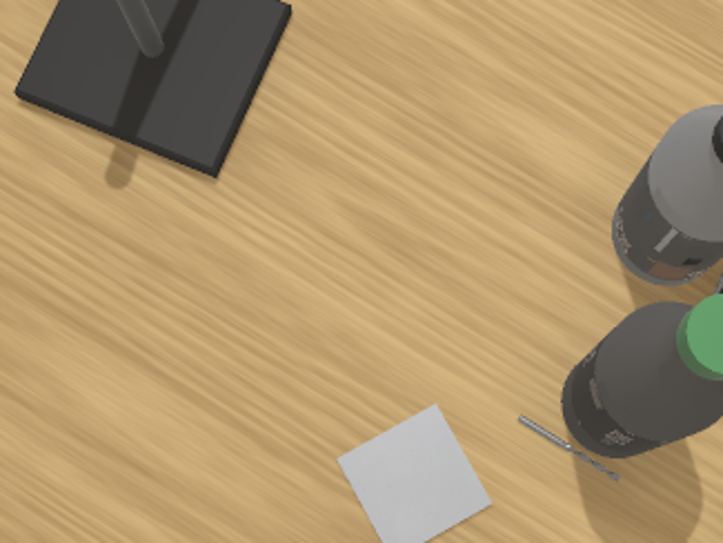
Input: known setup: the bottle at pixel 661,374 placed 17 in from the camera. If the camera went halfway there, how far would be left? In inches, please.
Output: 8.5 in
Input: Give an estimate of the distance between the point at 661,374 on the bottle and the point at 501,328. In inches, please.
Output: 6.6 in
